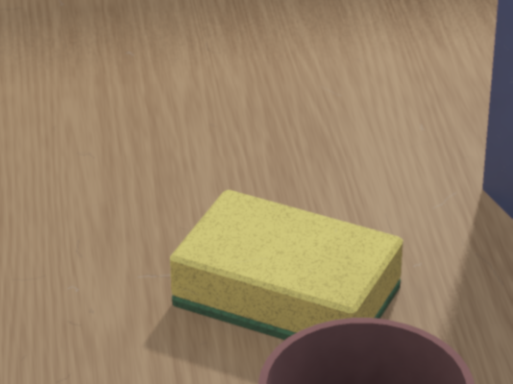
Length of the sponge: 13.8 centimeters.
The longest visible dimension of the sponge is 13.8 centimeters.
